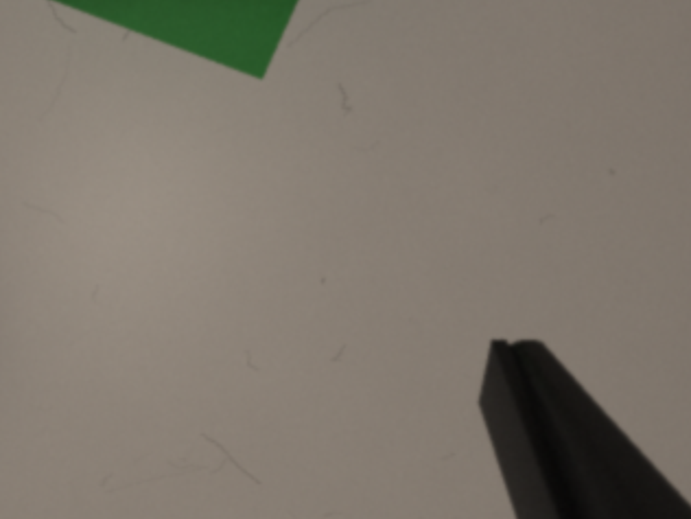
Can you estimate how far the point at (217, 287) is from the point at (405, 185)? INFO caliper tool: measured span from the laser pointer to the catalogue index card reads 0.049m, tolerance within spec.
0.065m
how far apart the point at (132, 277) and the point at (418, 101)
0.1m
